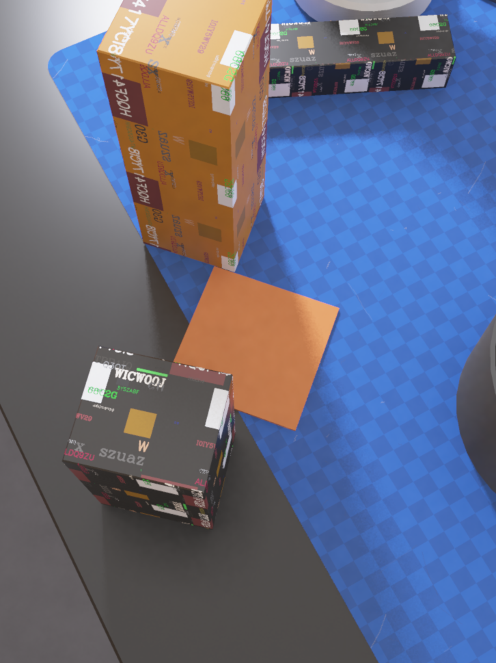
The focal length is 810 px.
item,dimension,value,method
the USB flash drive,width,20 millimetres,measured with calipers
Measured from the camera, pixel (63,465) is 560 millimetres away.
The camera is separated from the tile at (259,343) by 590 millimetres.
